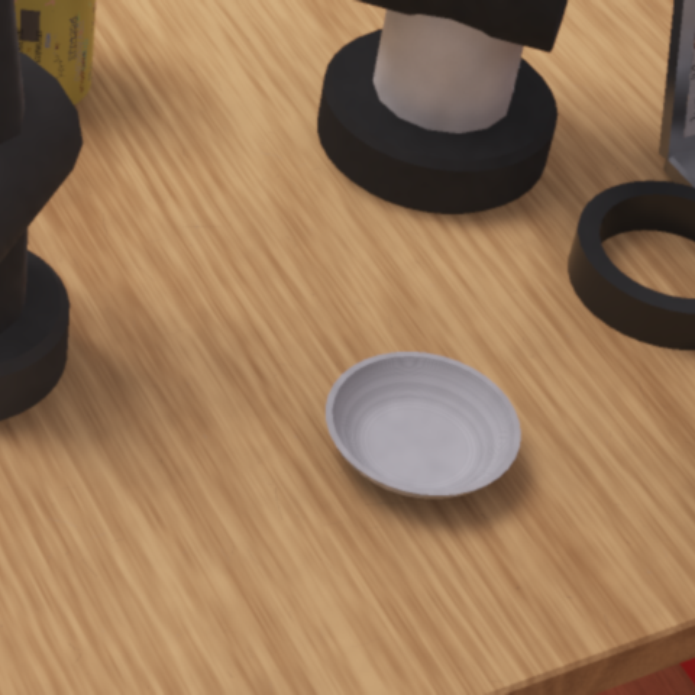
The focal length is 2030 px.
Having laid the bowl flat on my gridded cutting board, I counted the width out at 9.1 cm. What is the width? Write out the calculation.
Actual span = 9.1 cm (your figure)
No estimate is needed, so the answer is 9.1 cm.
